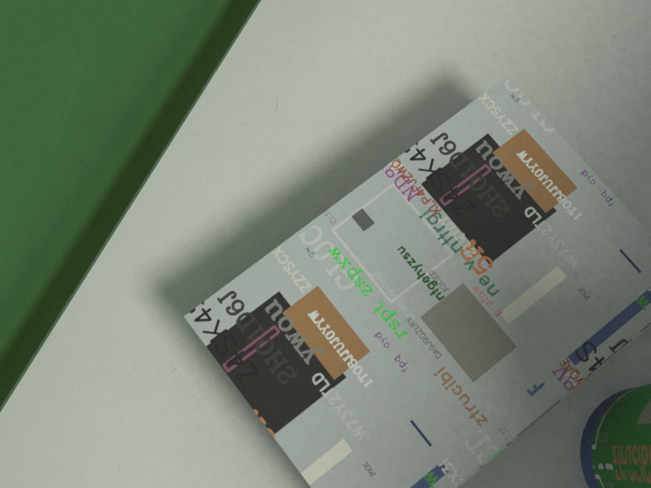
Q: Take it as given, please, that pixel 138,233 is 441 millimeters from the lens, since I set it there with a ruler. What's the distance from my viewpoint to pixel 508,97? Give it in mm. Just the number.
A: 419
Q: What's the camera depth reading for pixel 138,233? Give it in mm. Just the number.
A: 441
